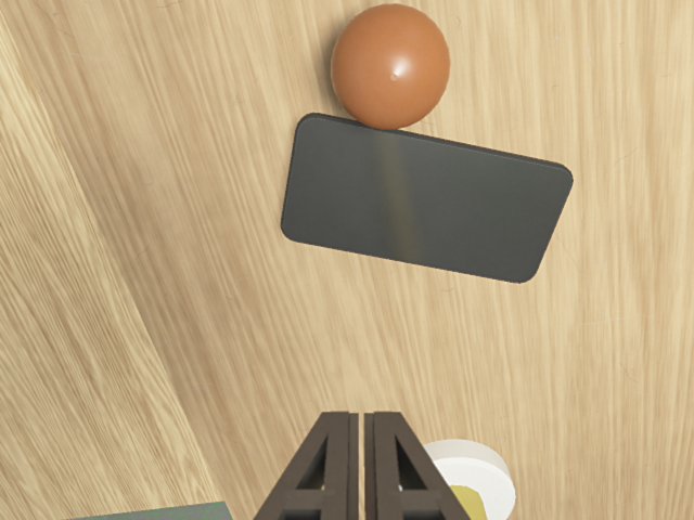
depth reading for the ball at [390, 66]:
22.1 cm.
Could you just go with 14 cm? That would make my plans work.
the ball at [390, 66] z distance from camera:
22.1 cm.
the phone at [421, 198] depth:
29.6 cm.
